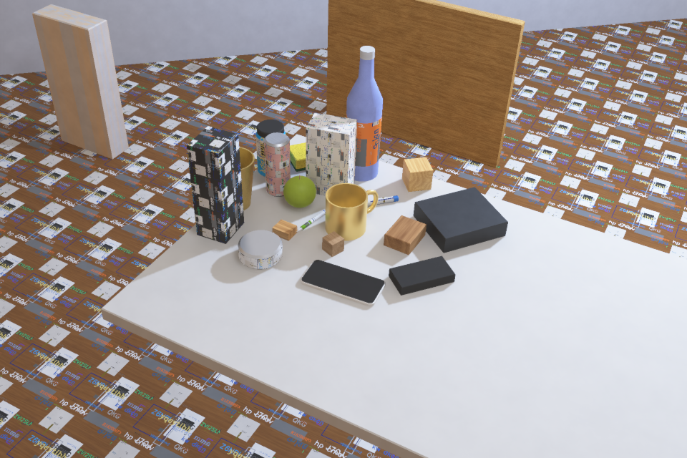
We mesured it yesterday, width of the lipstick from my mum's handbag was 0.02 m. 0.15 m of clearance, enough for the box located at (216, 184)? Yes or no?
Yes.
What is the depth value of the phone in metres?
1.48
